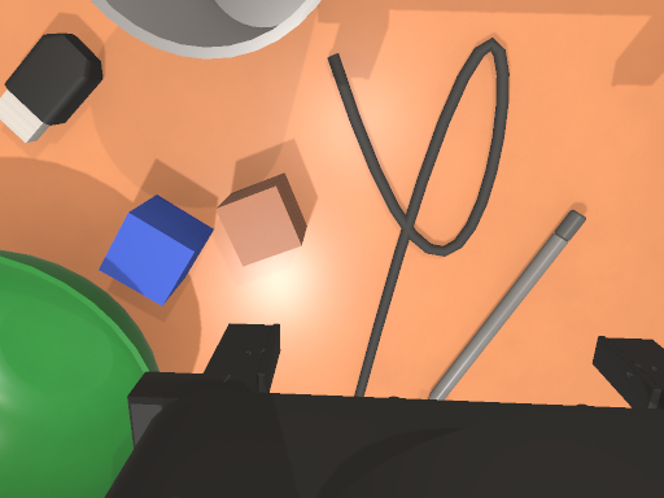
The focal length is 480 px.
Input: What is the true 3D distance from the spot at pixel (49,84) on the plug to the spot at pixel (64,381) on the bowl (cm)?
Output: 17.2
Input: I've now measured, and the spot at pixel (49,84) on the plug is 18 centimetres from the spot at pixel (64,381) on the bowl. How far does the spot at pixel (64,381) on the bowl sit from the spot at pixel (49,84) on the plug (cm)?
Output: 18
